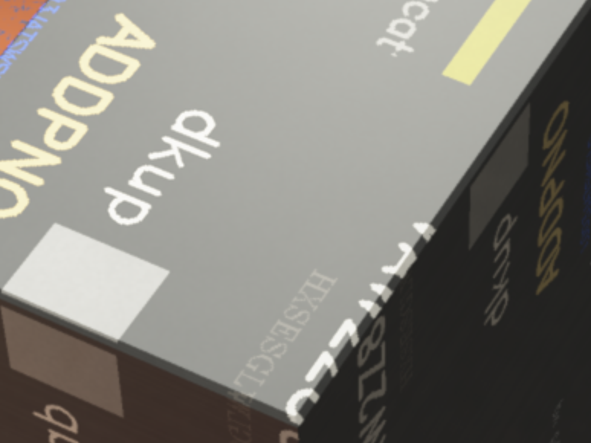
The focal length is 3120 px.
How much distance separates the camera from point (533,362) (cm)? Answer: 43
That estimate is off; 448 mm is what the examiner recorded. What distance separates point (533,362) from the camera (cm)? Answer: 44.8
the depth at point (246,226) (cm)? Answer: 38.4
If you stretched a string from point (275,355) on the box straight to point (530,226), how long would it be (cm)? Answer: 6.2
